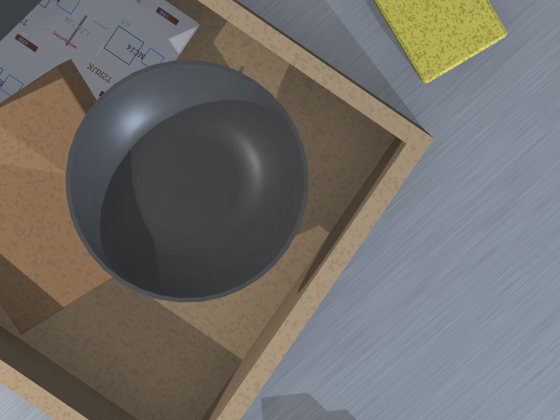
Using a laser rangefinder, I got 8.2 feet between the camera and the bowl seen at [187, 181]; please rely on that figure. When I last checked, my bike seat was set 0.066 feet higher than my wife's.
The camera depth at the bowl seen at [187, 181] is 8.2 feet.
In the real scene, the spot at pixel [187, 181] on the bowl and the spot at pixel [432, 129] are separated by 0.6 feet, point to point.
